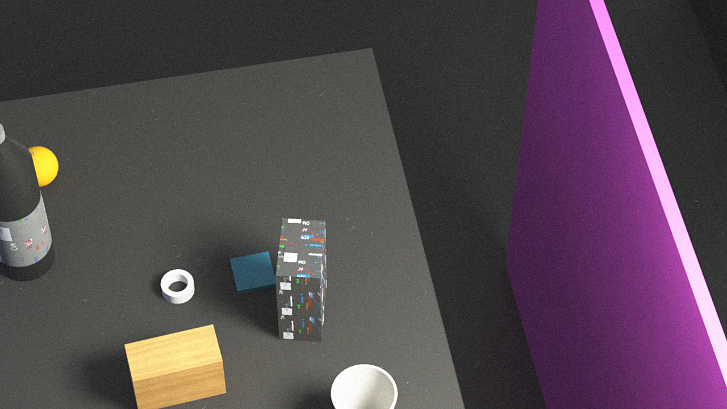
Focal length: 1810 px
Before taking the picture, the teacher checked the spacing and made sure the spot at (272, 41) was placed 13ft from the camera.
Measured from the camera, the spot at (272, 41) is 13ft away.
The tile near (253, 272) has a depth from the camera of 8.9ft.
